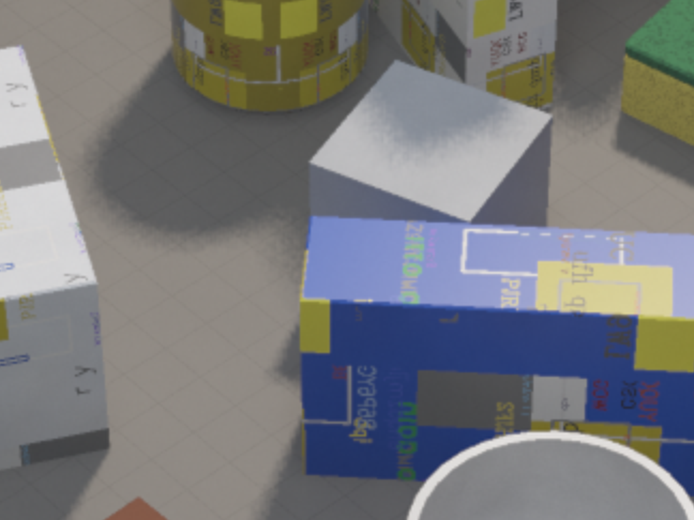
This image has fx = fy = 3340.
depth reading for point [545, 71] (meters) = 1.23
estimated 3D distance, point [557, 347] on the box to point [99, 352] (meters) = 0.15
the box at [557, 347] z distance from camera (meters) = 1.06
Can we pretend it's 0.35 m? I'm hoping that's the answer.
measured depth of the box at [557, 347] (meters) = 1.06
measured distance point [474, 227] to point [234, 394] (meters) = 0.11
